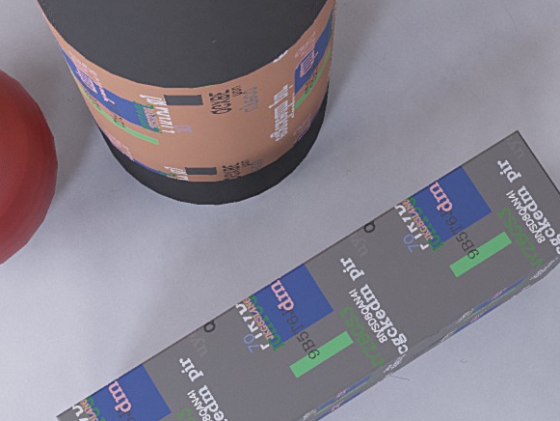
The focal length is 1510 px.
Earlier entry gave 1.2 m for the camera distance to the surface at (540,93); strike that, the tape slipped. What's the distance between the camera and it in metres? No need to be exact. Approx. 0.57 m
